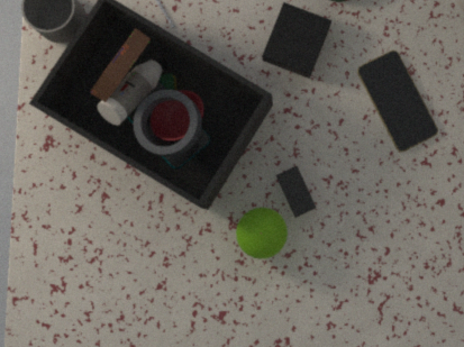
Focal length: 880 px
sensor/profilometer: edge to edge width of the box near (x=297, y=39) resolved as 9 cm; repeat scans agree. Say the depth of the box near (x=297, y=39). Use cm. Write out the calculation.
Actual span = 9.0 cm (your figure)
Endpoints: (271, 30), (321, 49)
Span in the image = √((321 − 271)² + (49 − 30)²) = 53 px
Distance from the camera = focal length × actual span / span in the image = 880 × 9.0 / 53 = 149.4 cm
